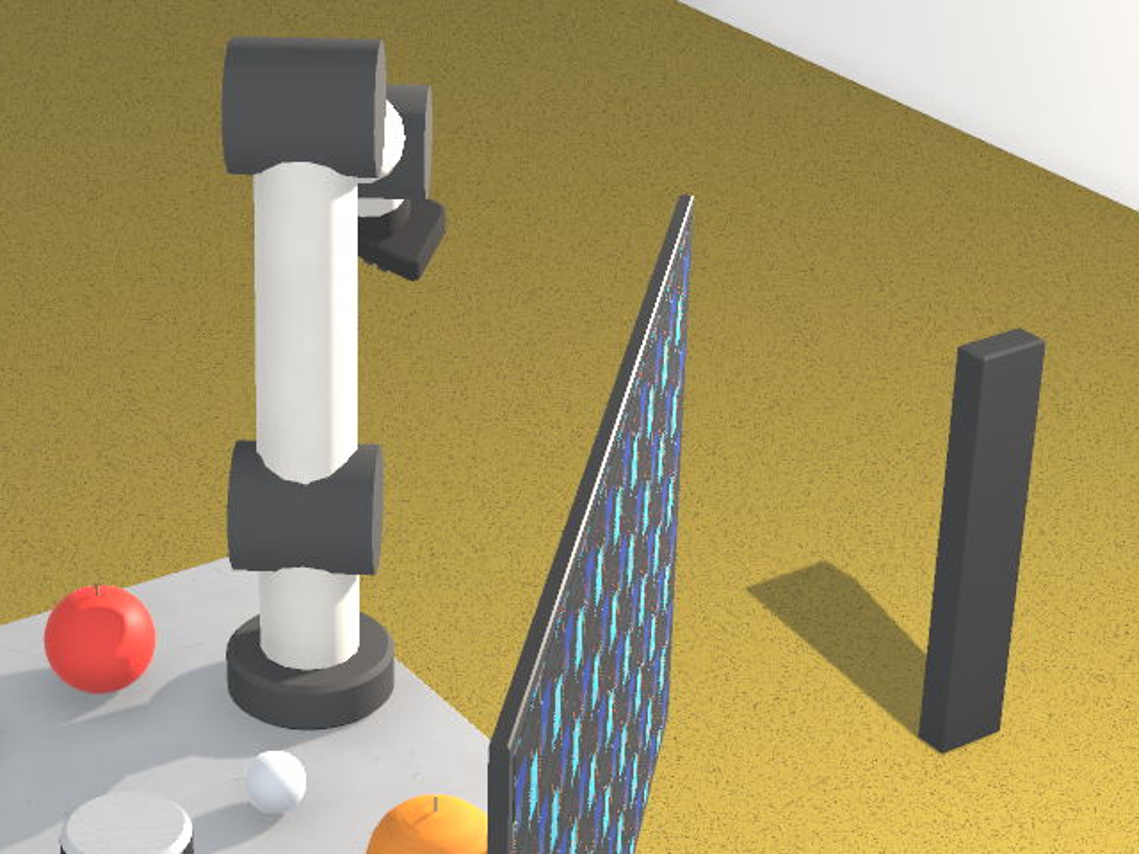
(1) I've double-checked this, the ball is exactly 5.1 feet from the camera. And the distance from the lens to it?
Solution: 5.1 feet
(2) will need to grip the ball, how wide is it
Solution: 0.1 feet
